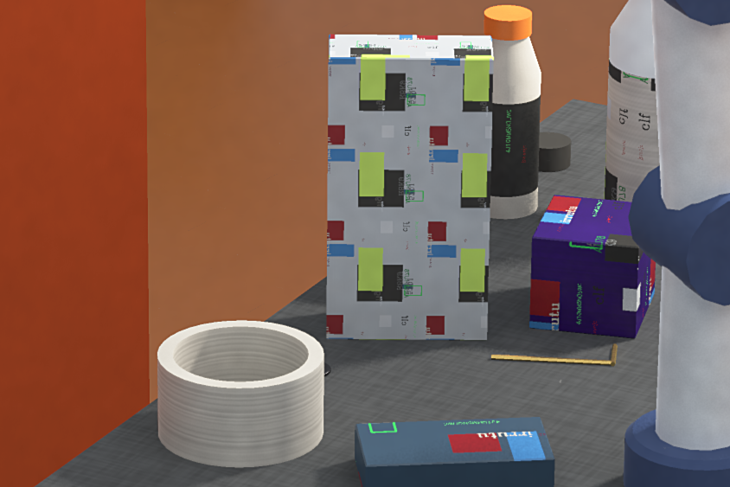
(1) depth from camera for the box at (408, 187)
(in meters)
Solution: approx. 2.43 m
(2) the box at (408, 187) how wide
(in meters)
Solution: approx. 0.09 m
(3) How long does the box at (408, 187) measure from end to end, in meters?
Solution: approx. 0.18 m
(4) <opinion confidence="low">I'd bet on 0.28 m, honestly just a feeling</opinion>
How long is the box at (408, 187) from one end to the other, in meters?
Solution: approx. 0.18 m
